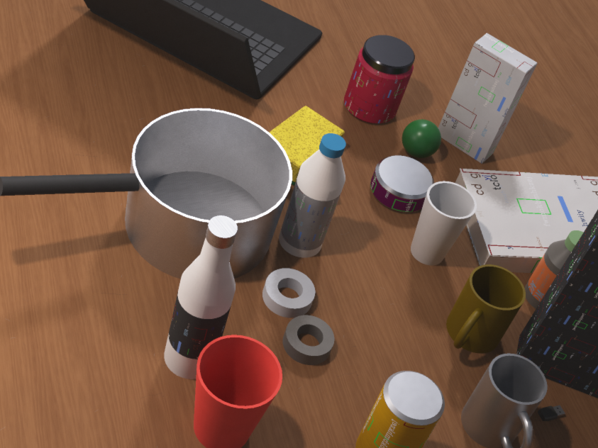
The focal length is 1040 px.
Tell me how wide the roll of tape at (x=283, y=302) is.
The physical width of the roll of tape at (x=283, y=302) comes out to 6.1 centimeters.

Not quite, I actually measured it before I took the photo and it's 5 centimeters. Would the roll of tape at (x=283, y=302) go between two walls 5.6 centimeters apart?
Yes

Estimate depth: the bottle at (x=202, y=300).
Measured from the camera, the bottle at (x=202, y=300) is 90 centimeters away.

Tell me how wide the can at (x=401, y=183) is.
The width across the can at (x=401, y=183) works out to 6.3 centimeters.

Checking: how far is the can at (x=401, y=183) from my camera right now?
In camera coordinates, the can at (x=401, y=183) has a depth of 117.9 centimeters.

